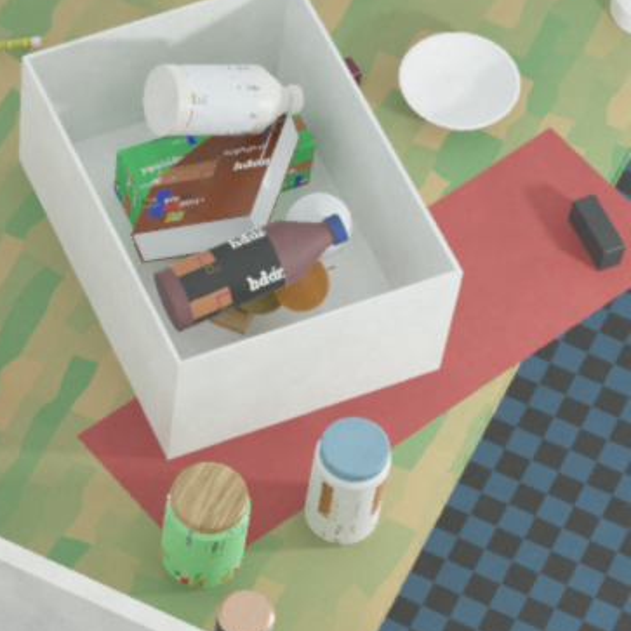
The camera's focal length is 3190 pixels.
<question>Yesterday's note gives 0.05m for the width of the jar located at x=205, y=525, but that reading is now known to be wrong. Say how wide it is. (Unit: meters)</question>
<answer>About 0.08m</answer>
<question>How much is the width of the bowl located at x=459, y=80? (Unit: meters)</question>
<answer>About 0.13m</answer>
